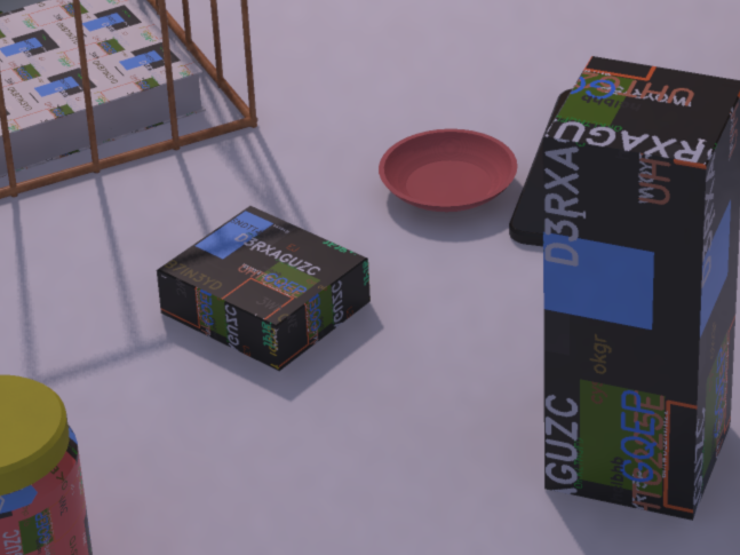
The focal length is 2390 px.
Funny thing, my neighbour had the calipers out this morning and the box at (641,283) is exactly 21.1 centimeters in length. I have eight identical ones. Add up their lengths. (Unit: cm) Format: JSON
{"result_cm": 168.8}
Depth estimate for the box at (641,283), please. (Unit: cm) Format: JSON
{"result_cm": 105}
